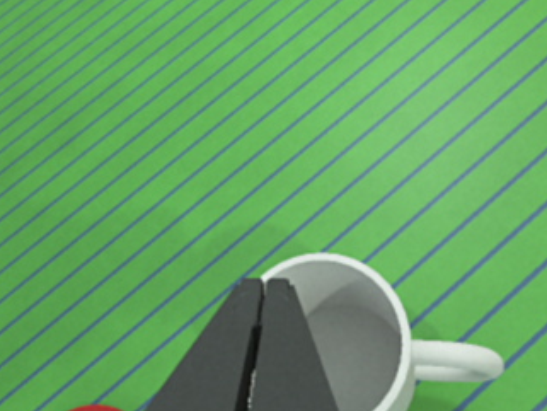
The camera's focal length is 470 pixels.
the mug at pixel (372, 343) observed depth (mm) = 253
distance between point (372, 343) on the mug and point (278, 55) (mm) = 235
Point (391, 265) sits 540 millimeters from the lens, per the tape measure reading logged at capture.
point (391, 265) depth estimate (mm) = 540
